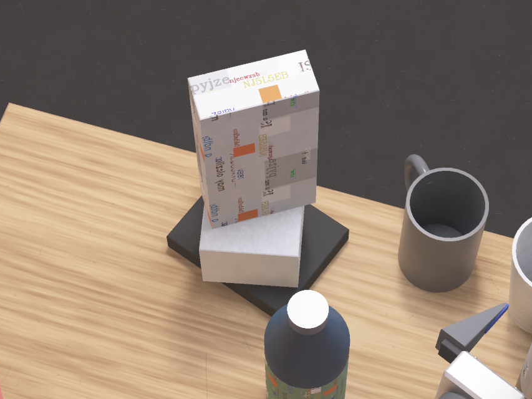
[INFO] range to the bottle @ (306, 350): 108.7 cm
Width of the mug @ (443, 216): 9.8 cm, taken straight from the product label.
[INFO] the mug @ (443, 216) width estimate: 9.8 cm
